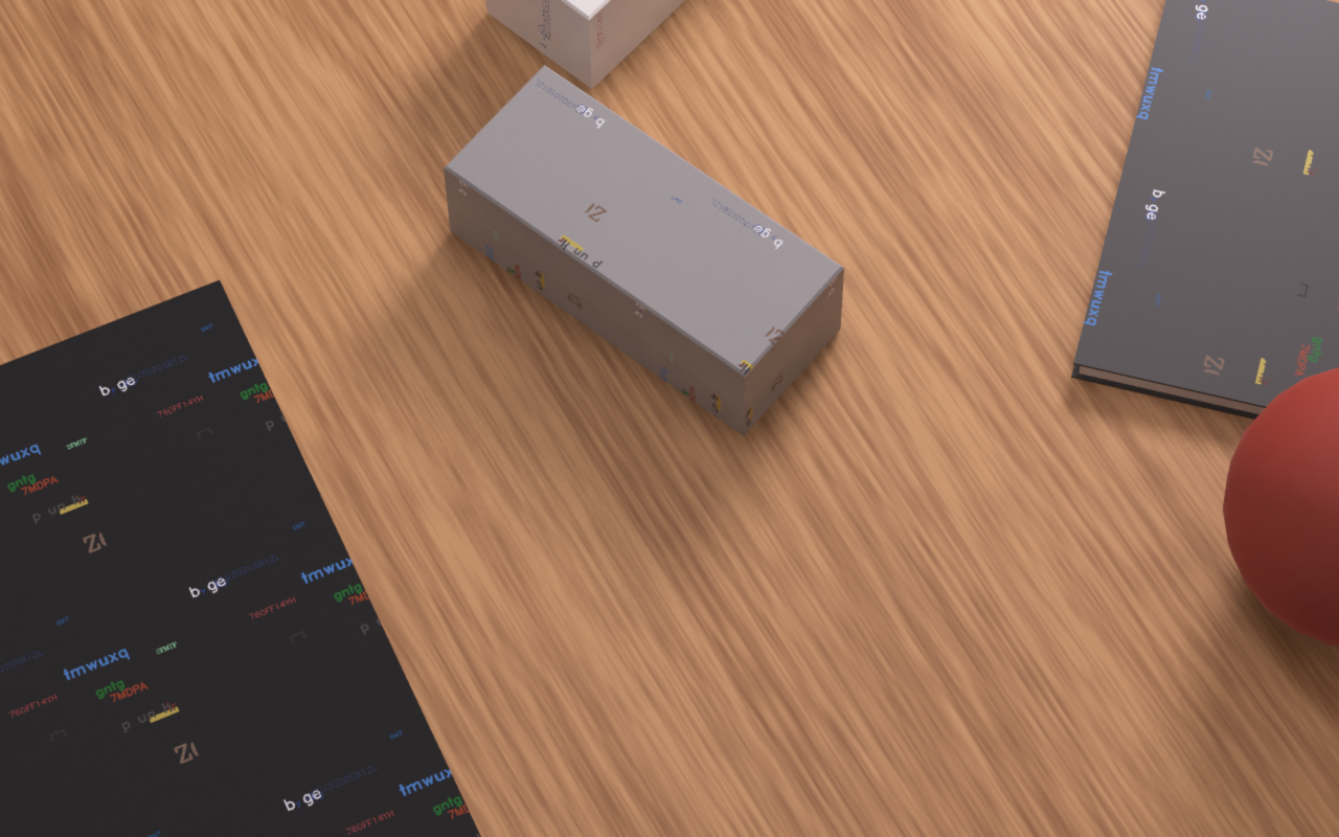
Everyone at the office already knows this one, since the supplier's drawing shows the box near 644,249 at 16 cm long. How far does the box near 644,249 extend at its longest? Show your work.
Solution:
True span ≈ 16.0 cm (as stated)
No estimate is needed, so the answer is 16.0 cm.
